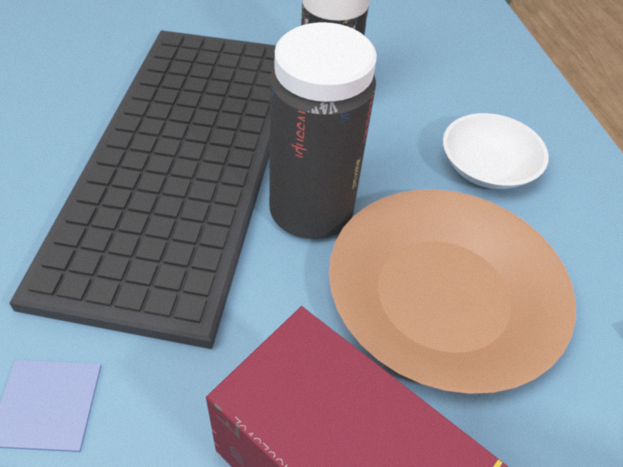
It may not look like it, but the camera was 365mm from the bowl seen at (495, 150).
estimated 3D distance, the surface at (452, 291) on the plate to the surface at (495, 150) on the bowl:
107mm
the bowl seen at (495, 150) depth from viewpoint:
365mm
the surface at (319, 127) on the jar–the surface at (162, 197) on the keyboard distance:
104mm
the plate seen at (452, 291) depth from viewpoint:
301mm
